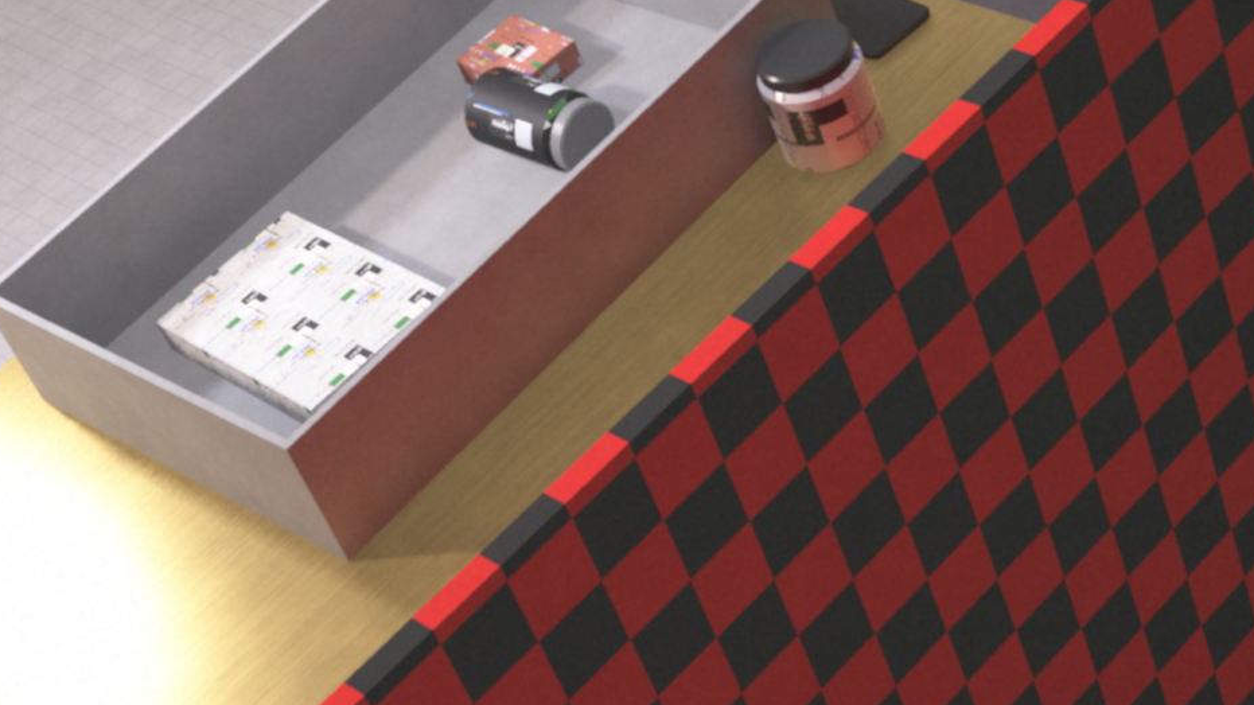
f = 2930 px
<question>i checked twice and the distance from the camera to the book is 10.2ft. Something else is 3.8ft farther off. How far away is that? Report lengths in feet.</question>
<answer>That would be 14ft.</answer>
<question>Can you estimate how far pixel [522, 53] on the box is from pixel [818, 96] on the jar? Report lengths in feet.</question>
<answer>Straight line: 1.6ft.</answer>
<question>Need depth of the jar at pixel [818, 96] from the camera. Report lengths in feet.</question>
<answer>9.8ft.</answer>
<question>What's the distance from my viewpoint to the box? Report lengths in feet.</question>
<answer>11ft from the camera.</answer>
